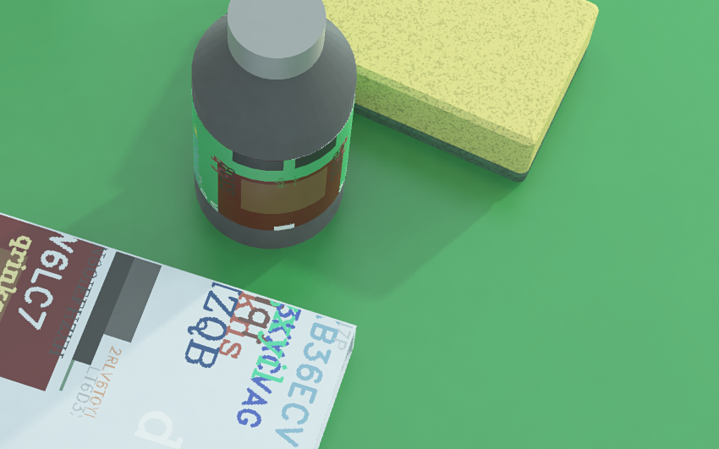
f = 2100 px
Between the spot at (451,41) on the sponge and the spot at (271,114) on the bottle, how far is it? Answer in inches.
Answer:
approximately 4.1 inches
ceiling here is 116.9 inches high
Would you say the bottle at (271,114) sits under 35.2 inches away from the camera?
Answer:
yes
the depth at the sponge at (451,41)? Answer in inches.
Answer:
approximately 28.8 inches
